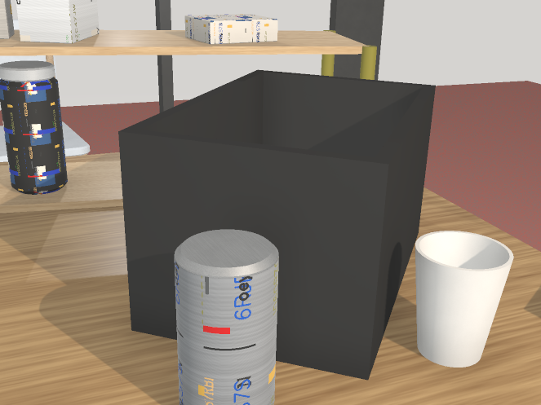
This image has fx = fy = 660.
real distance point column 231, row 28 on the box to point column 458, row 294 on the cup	45.7 cm
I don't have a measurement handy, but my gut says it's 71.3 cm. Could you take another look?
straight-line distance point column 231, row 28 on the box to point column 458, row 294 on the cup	45.7 cm
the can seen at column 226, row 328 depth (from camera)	40.3 cm
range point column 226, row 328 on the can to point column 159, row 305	14.4 cm
